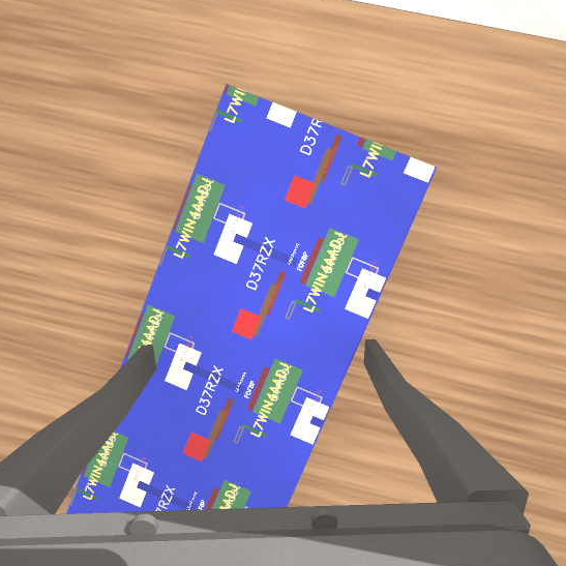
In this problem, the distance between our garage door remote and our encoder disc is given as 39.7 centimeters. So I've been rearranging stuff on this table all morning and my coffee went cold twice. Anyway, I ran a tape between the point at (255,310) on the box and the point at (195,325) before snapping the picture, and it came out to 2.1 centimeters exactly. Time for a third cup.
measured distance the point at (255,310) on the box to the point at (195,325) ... 2.1 centimeters
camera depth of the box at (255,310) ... 10.8 centimeters
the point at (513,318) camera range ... 12.6 centimeters
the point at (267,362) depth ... 10.9 centimeters
